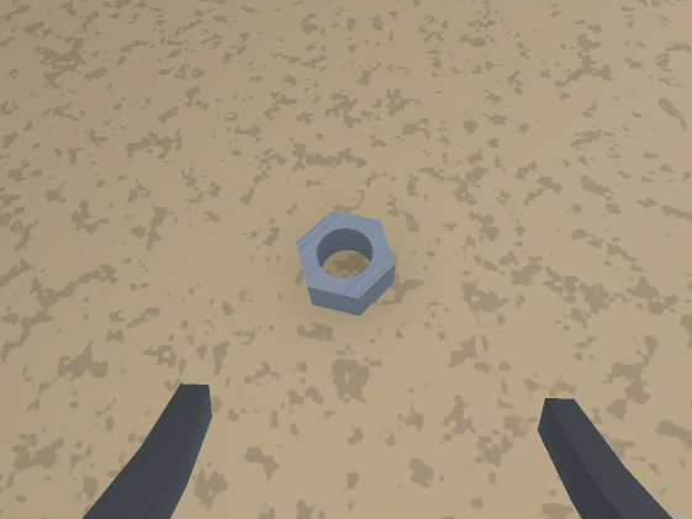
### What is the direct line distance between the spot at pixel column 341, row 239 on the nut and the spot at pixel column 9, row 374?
158 mm

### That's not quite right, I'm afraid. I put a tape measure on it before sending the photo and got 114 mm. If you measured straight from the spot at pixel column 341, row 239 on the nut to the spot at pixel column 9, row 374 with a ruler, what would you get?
114 mm

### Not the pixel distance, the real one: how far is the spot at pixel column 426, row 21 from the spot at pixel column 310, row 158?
92 mm

